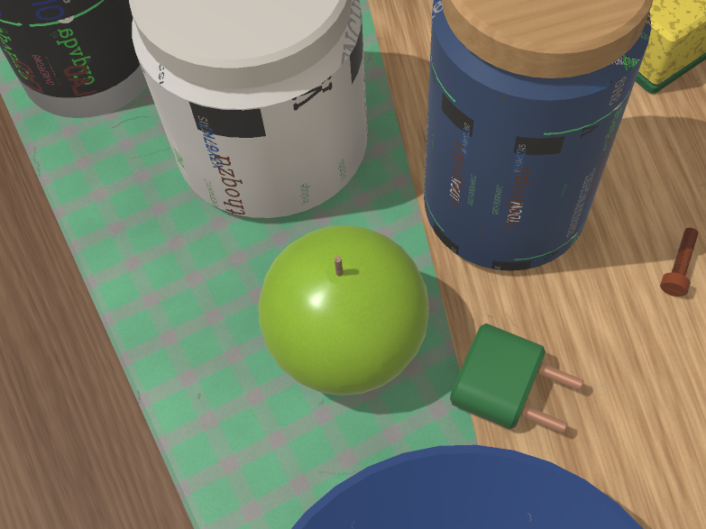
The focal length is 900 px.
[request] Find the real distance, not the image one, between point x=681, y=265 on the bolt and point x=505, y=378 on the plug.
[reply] 9.4 cm
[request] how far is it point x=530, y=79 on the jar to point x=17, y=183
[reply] 100.1 cm
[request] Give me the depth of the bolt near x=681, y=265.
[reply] 37 cm
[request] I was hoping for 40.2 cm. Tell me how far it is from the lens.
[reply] 37 cm
